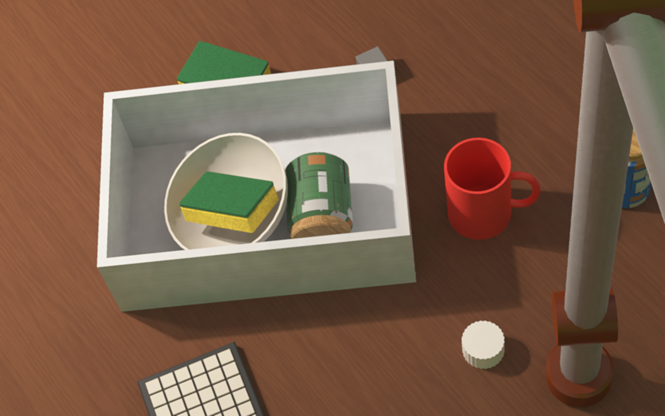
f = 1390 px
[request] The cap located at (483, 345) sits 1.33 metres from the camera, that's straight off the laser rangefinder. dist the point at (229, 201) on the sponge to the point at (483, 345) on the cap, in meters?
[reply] roughly 0.29 metres
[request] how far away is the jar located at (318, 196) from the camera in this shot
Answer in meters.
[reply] roughly 1.38 metres
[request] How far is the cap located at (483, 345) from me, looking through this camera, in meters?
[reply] 1.33 metres
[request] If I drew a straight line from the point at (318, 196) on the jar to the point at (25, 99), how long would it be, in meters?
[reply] roughly 0.4 metres
